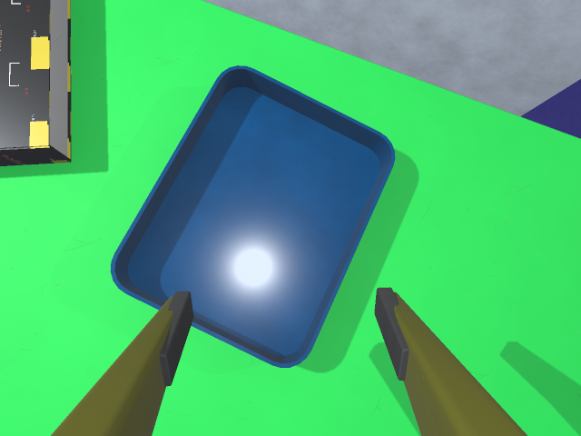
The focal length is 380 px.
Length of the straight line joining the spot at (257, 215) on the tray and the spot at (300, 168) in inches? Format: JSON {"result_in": 2}
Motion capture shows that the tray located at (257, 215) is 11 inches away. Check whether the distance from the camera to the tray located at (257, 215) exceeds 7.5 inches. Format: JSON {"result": true}
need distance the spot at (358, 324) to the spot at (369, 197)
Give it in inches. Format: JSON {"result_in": 3.7}
